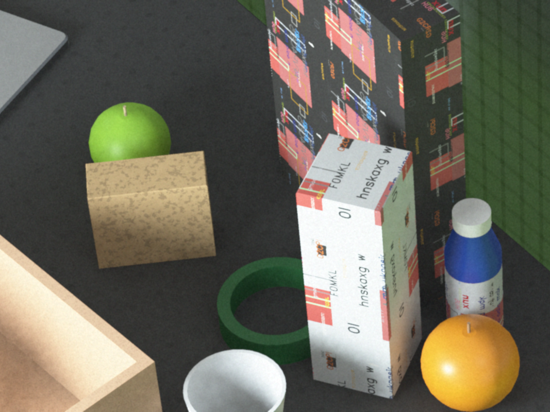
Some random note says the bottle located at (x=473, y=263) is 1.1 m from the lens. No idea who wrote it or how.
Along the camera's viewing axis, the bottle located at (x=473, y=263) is 2.2 m out.
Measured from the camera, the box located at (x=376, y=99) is 2.2 m away.
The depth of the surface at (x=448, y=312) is 2.2 m.
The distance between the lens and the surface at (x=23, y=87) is 2.5 m.
